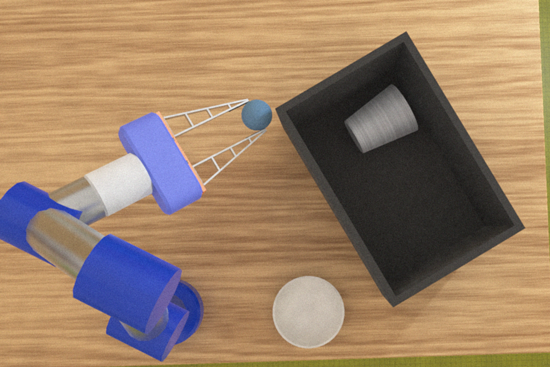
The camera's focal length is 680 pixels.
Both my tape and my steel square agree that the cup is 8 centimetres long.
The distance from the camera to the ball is 79 centimetres.
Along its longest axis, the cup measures 8 centimetres.
